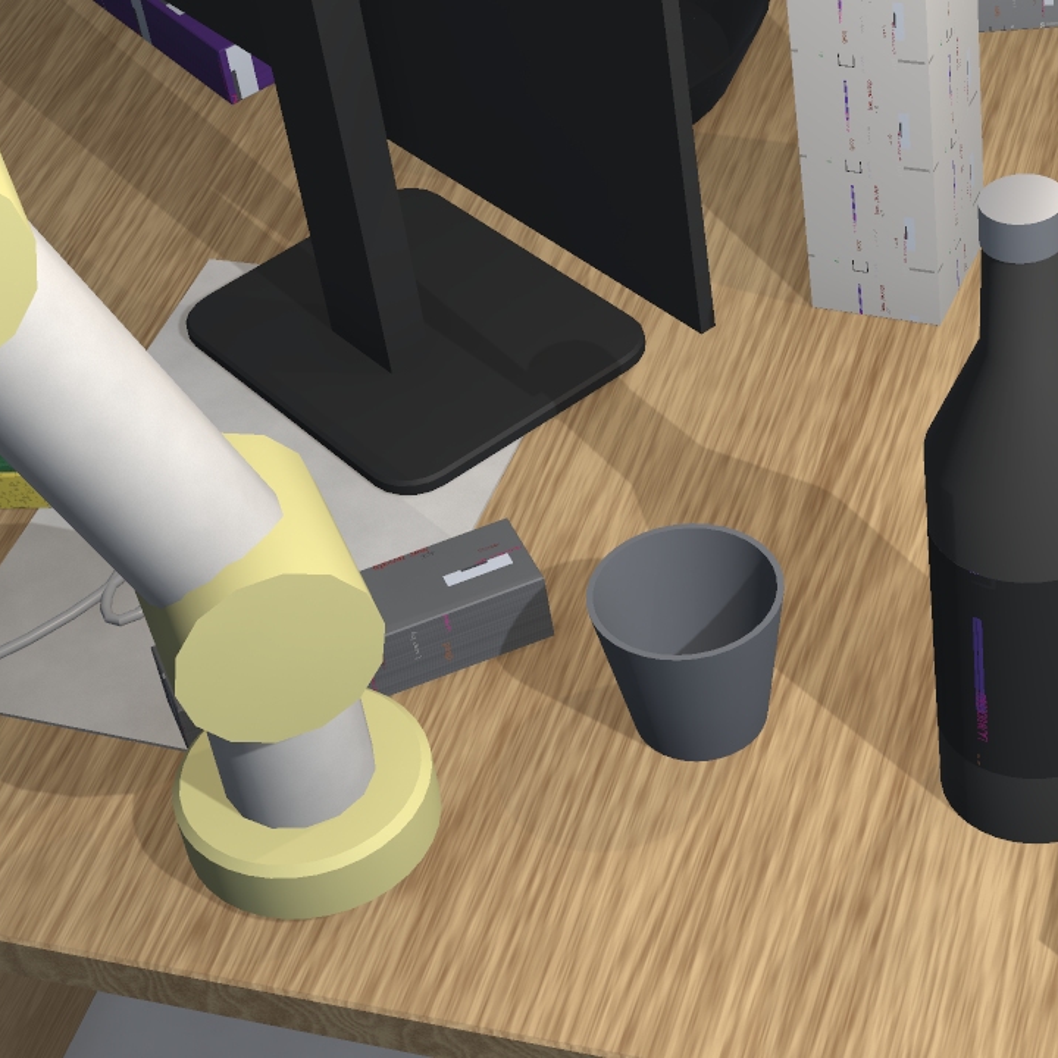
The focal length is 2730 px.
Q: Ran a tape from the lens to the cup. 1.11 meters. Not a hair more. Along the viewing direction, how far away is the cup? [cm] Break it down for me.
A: Depth = 111.0 cm, as given
Answer: 111.0 cm
